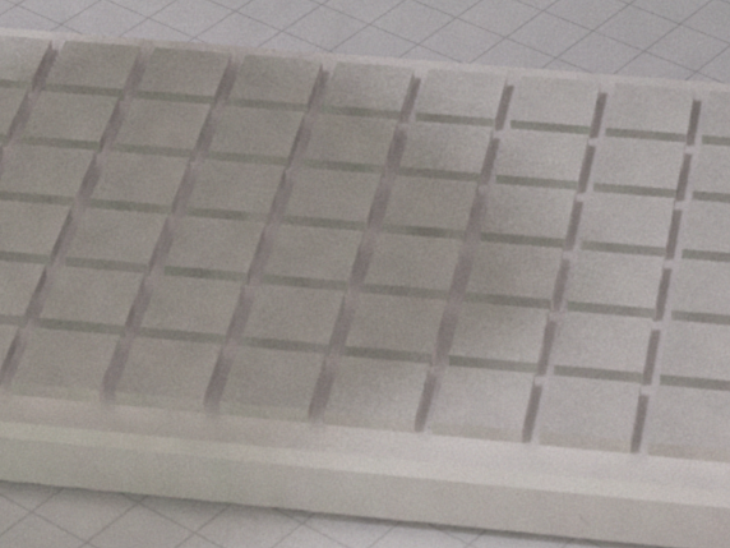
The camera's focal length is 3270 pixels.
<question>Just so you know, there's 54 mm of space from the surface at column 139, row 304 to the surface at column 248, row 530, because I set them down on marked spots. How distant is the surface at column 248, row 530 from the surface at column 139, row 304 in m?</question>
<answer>0.054 m</answer>
